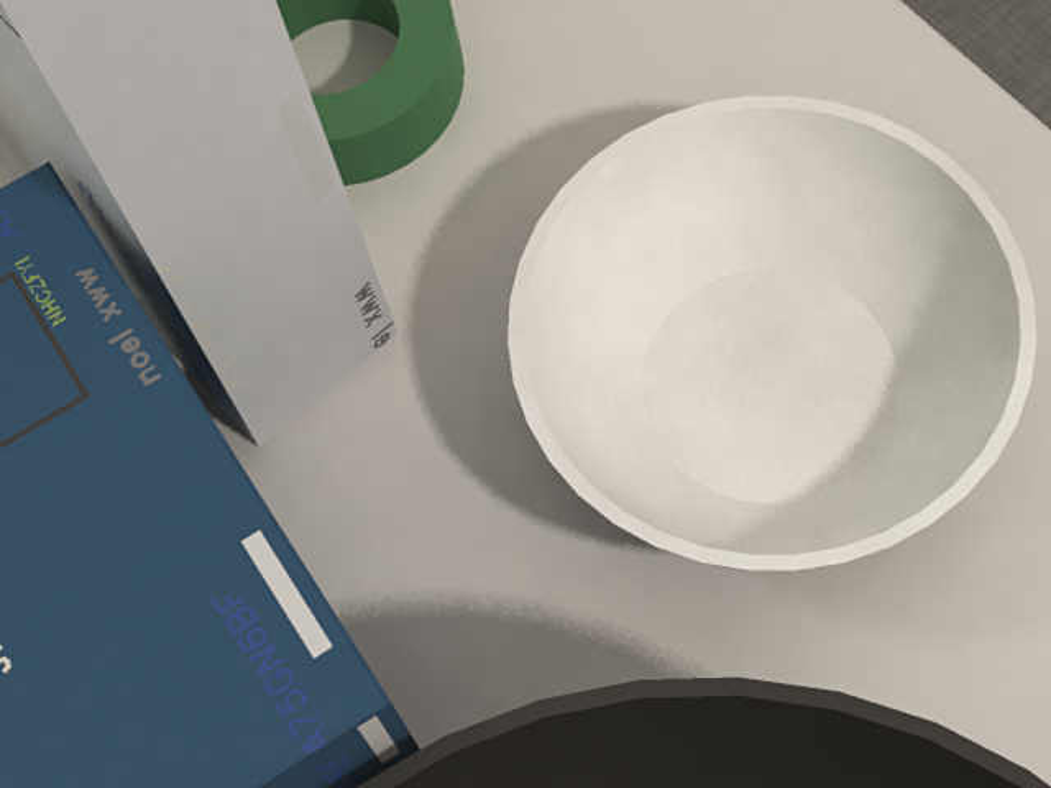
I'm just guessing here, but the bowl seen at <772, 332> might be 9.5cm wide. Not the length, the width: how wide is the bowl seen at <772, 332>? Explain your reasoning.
Distance from the camera ≈ 39.0 cm
Edge pixels: (508, 333), (1035, 333)
Apparent size = 1035 − 508 = 527 px
Focal length ≈ 2030 px
True size = distance from the camera × apparent size / focal length = 39.0 × 527 / 2030 = 10.1 cm
